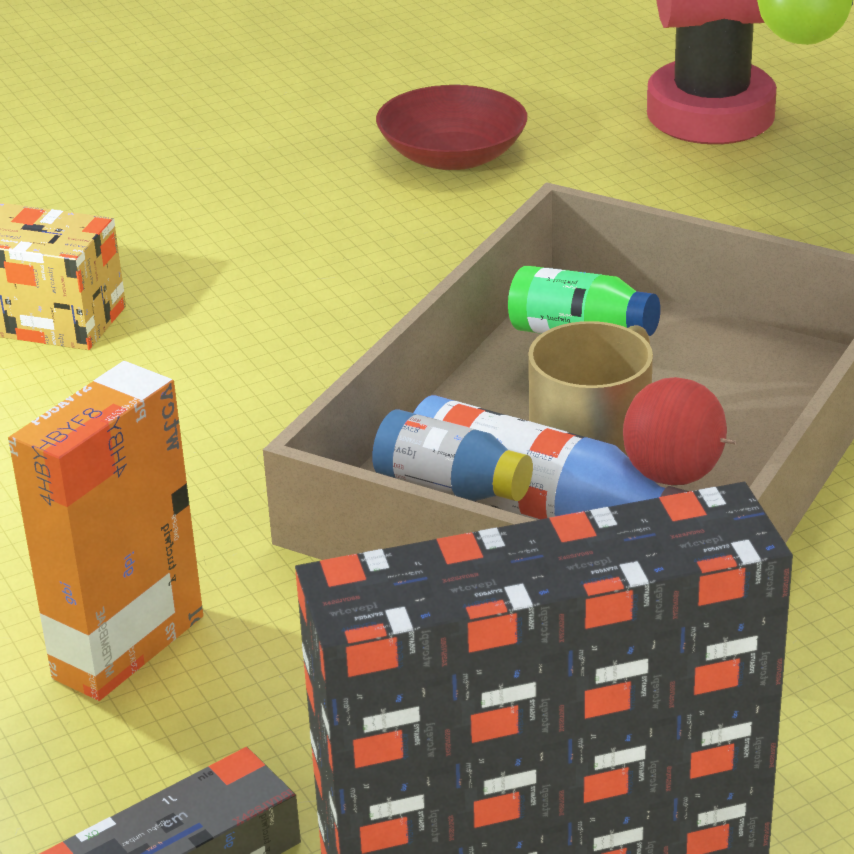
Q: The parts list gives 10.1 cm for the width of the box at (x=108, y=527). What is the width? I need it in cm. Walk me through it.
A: Actual size = 10.1 cm (as stated)
So the width is 10.1 cm.
